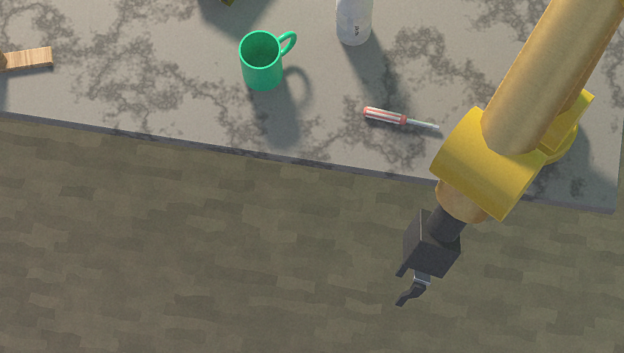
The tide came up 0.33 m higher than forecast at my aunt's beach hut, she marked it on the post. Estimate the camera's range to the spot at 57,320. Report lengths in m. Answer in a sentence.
The depth is 2.58 m.
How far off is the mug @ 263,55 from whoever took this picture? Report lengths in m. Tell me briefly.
1.87 m or so.
